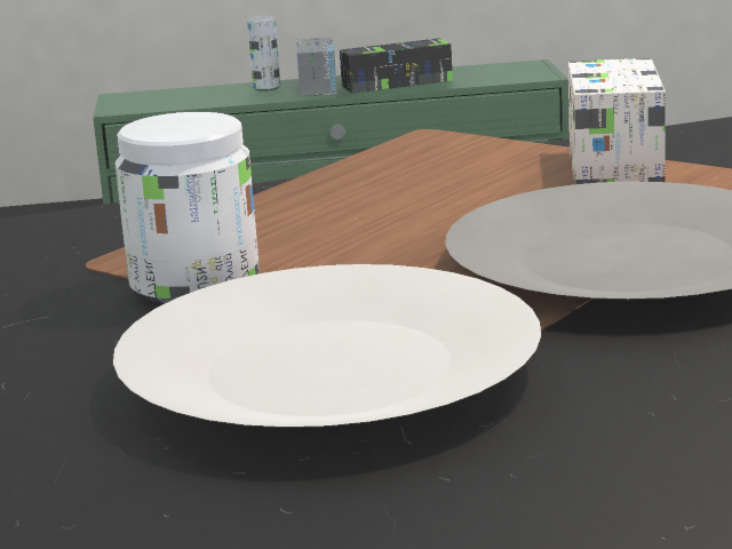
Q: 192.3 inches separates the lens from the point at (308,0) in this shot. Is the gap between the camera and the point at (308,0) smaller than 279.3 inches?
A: yes
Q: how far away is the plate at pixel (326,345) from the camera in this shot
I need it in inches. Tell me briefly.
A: The distance from the camera to the plate at pixel (326,345) is 43.4 inches.
